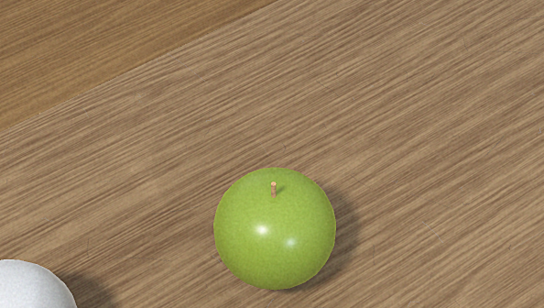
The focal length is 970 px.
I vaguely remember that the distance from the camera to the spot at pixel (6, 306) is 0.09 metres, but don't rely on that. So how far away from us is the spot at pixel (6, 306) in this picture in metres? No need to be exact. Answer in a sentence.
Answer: The scene depth at the spot at pixel (6, 306) is 0.44 metres.
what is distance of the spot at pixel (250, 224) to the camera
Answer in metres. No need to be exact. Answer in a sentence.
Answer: The distance between the lens and the spot at pixel (250, 224) is 0.47 metres.
